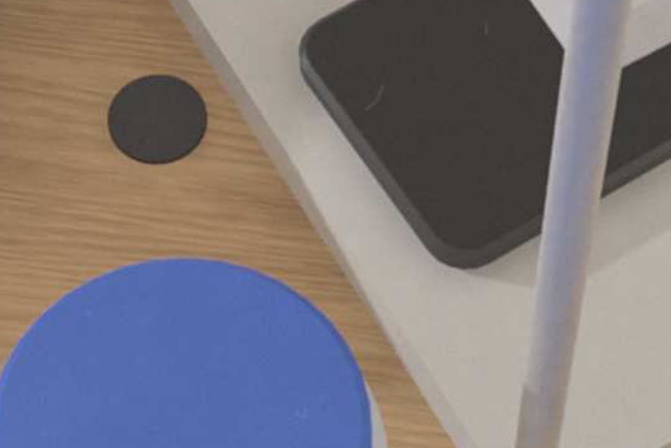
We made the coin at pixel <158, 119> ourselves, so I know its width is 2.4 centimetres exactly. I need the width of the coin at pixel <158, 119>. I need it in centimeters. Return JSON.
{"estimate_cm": 2.4}
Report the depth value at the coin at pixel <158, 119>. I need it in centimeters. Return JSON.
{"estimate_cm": 66.4}
